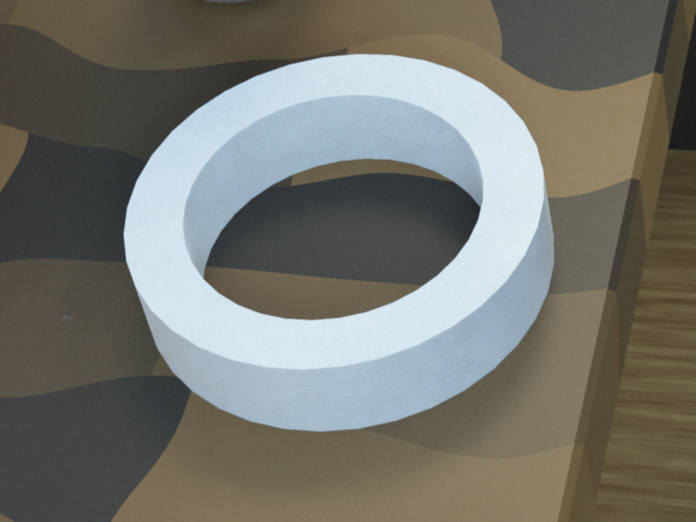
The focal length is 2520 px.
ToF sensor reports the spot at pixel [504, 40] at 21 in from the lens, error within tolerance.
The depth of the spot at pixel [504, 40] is 21 in.
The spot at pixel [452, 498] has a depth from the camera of 18 in.
